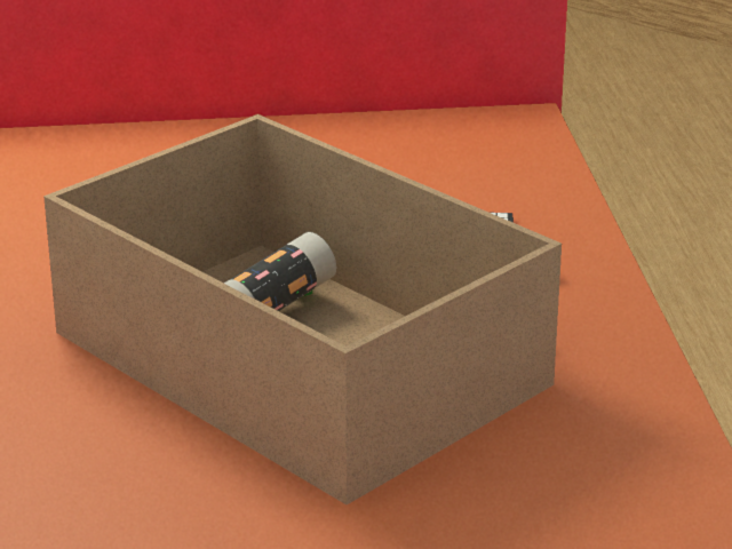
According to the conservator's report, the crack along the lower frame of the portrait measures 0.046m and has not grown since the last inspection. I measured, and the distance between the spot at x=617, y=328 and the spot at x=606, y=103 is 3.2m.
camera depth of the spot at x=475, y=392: 2.4m.
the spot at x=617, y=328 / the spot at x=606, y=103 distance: 3.2m.
